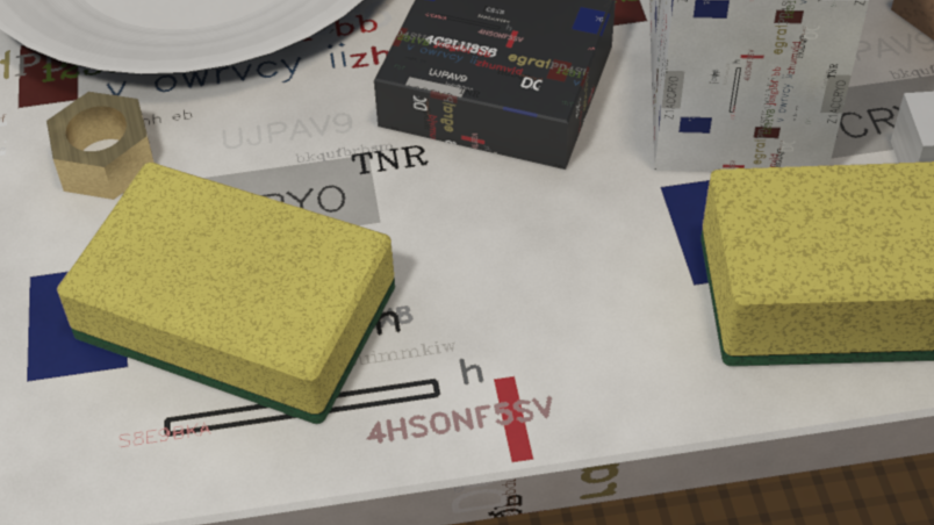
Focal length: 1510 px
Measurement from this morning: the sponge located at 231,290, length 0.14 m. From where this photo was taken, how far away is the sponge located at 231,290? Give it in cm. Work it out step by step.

Real size = 14.0 cm (as stated)
Endpoints: (93, 237), (369, 335)
Size in the image = √((369 - 93)² + (335 - 237)²) = 293 px
Depth = focal length · real size / size in the image = 1510 · 14.0 / 293 = 72.2 cm
